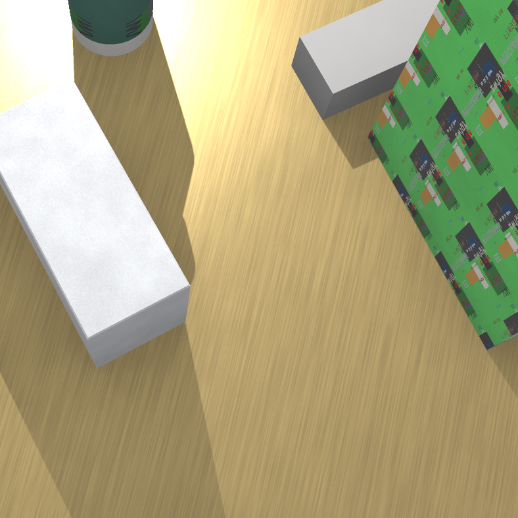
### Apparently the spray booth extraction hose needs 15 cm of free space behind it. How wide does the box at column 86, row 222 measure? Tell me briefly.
Around 6 cm, I'd say.

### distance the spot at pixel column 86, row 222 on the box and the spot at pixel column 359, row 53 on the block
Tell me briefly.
20.1 cm

